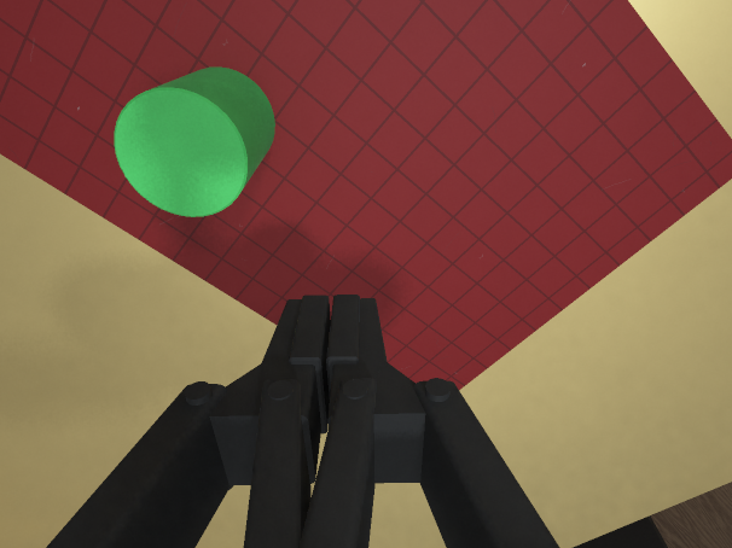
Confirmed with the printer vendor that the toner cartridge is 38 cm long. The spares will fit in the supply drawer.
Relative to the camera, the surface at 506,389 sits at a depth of 30 cm.
